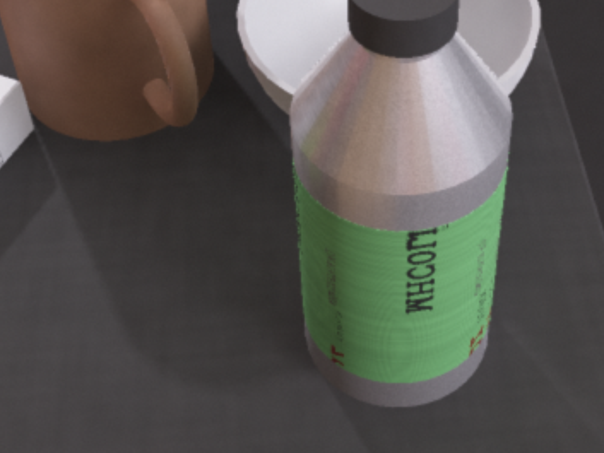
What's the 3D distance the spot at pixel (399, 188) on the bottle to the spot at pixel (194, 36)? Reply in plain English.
My estimate is 7.3 in.
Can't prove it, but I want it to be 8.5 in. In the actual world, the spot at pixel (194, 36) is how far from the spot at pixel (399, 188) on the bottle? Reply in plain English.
It comes to 7.3 in.
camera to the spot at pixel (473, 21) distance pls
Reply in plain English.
Around 20.3 in.
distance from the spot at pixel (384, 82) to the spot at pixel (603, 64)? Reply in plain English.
About 45.6 in apart.
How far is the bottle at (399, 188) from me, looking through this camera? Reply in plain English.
13.2 in.
